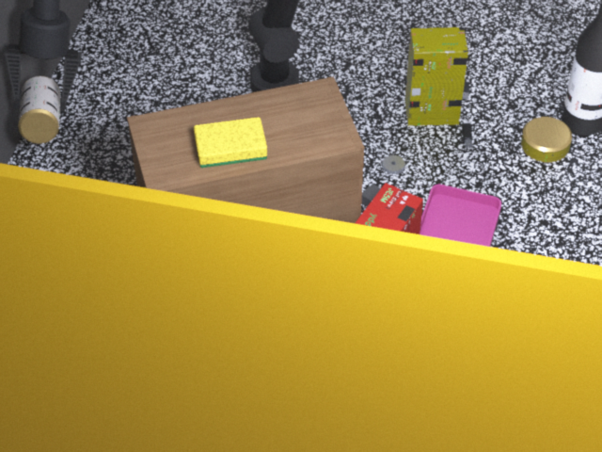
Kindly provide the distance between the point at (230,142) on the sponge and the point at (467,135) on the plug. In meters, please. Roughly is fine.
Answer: around 0.6 meters
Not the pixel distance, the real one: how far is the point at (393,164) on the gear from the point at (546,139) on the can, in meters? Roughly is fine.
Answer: around 0.3 meters
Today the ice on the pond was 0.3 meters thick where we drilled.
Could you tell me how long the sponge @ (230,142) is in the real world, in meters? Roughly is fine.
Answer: around 0.1 meters
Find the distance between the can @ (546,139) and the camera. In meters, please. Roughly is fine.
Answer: around 2.3 meters
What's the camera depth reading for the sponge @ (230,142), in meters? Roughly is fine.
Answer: around 1.9 meters
